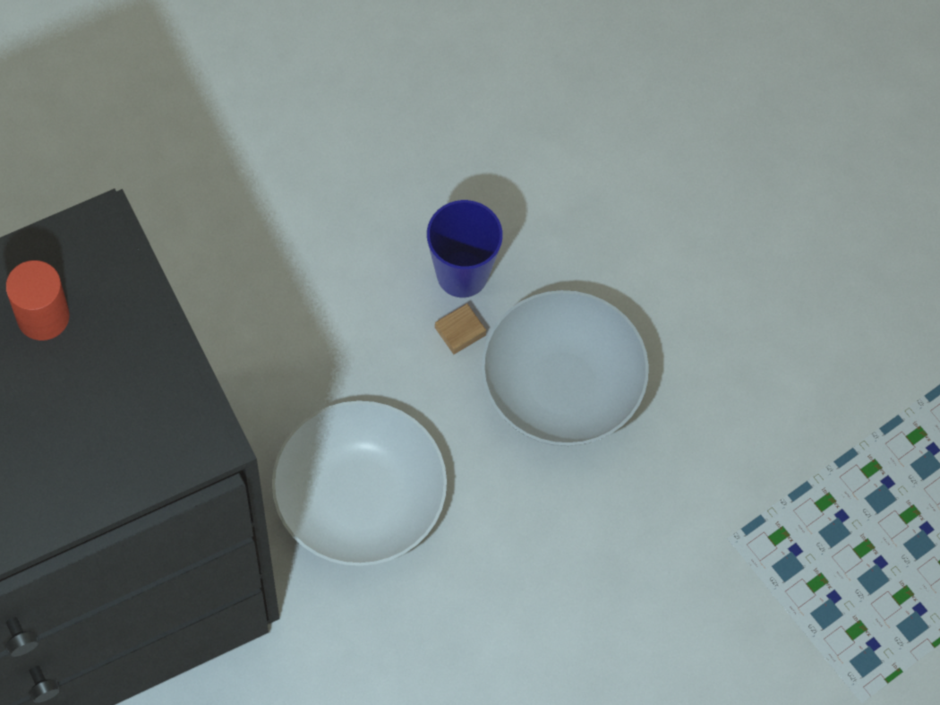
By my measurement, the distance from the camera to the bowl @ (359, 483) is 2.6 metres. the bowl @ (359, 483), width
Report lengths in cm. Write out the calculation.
Distance from the camera ≈ 260.0 cm, as given
Opposite edges: (282, 521), (436, 444)
Span in the image = √((436 − 282)² + (521 − 444)²) = 172 px
Focal length ≈ 2650 px
True span = distance from the camera × span in the image ÷ focal length = 260.0 × 172 ÷ 2650 = 16.9 cm
